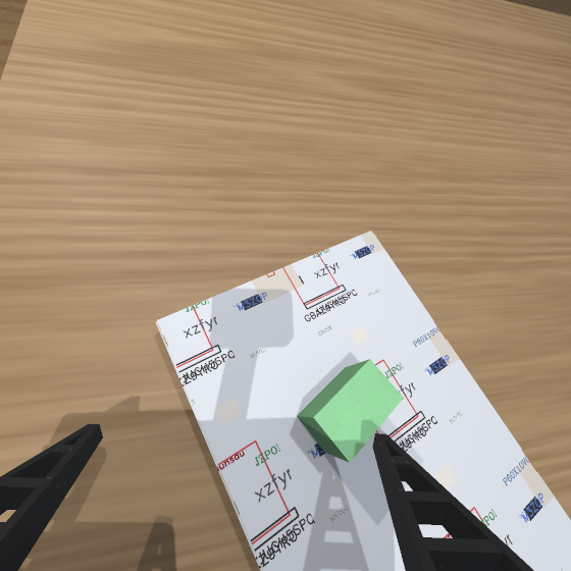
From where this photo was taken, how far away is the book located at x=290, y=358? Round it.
6 inches
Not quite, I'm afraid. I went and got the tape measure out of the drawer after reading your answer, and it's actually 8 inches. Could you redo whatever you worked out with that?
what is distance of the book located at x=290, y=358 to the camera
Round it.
8 inches
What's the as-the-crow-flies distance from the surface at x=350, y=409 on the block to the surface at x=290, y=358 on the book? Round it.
2 inches
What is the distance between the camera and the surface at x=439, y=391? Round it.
9 inches
